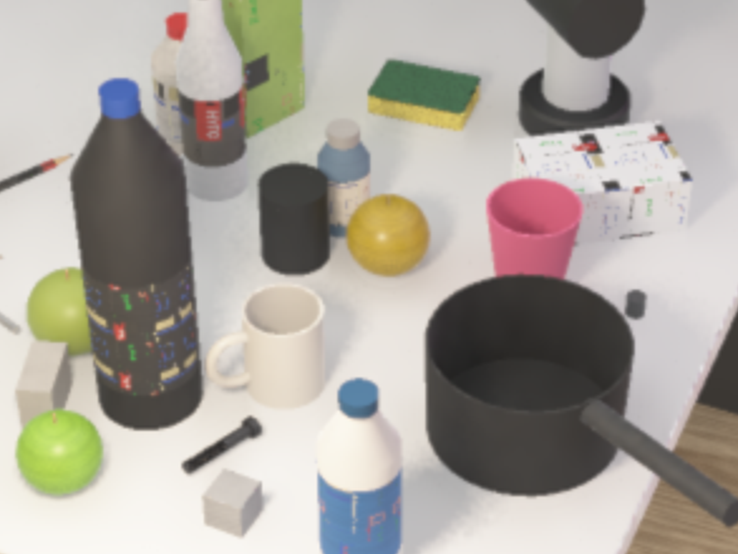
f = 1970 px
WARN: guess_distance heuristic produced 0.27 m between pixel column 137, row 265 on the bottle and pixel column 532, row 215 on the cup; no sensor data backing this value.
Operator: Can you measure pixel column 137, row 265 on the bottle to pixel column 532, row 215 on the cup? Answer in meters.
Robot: 0.41
